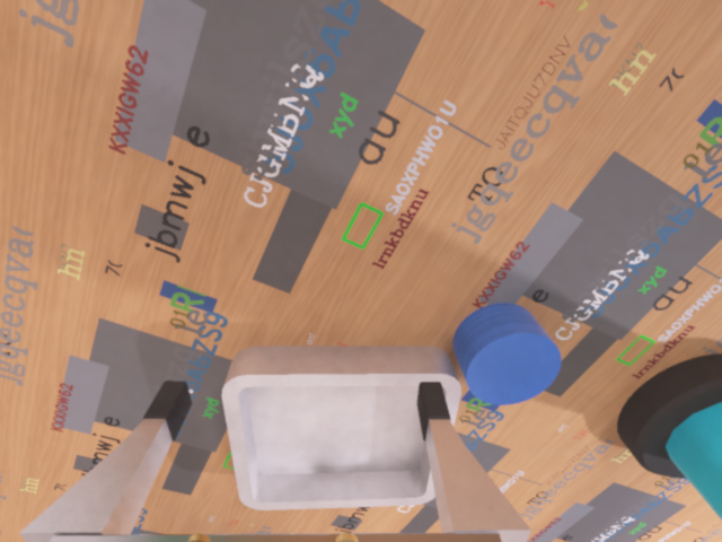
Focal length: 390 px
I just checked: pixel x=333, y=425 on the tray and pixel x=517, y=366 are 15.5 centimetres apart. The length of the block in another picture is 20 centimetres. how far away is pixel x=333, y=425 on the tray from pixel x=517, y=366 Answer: 15.5 centimetres
